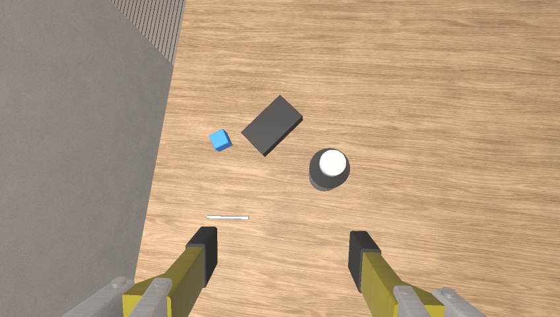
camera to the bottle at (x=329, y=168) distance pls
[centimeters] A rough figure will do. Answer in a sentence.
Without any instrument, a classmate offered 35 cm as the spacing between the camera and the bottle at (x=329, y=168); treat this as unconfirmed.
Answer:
The range from the camera to the bottle at (x=329, y=168) is 30 cm.
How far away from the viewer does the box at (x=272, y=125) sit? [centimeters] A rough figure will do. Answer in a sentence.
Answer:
The camera is separated from the box at (x=272, y=125) by 45 cm.
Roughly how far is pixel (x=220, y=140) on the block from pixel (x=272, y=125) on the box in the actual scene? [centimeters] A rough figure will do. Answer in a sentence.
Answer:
From pixel (x=220, y=140) on the block to pixel (x=272, y=125) on the box it is 9 cm.
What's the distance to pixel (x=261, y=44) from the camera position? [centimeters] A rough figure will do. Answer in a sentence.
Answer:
The distance from the camera to pixel (x=261, y=44) is 51 cm.
